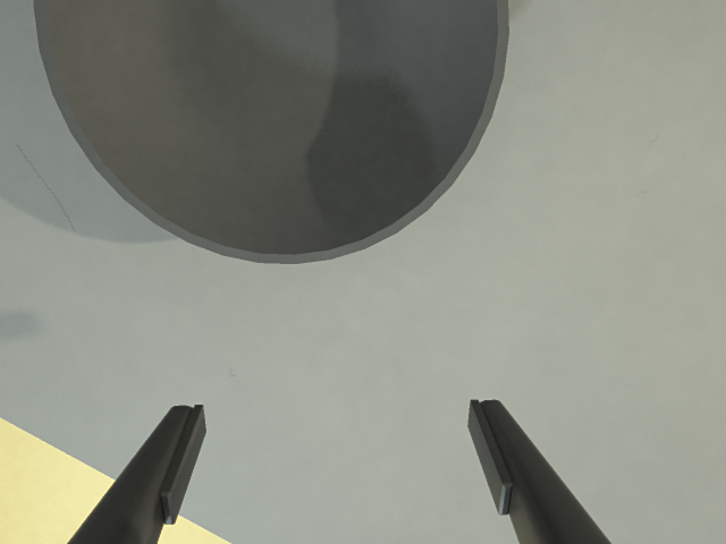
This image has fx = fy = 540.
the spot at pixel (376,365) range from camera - 21 cm.
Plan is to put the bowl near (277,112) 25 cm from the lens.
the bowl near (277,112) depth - 17 cm.
